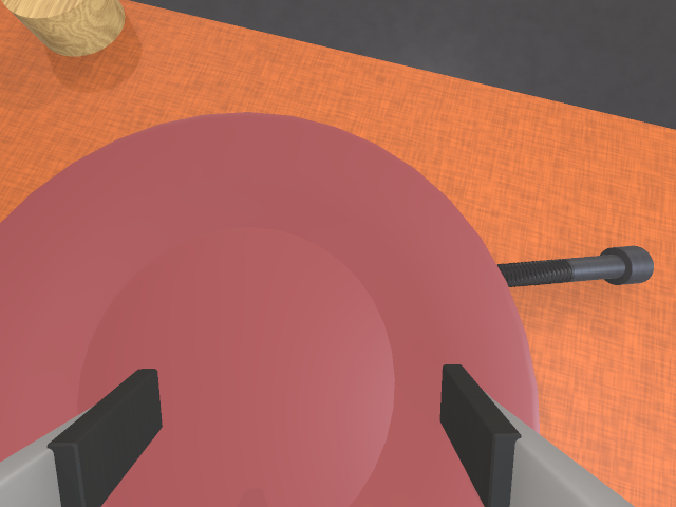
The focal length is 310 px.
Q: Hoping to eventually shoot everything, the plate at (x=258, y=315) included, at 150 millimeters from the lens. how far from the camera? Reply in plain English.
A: The camera depth at the plate at (x=258, y=315) is 152 millimeters.
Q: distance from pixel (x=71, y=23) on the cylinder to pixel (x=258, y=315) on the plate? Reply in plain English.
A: Taking depth into account, pixel (x=71, y=23) on the cylinder and pixel (x=258, y=315) on the plate are 197 millimeters apart.
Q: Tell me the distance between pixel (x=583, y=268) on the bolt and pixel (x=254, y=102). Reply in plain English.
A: The distance from pixel (x=583, y=268) on the bolt to pixel (x=254, y=102) is 196 millimeters.
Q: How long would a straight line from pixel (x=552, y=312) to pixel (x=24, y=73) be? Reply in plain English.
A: Going straight from pixel (x=552, y=312) to pixel (x=24, y=73) covers 333 millimeters.
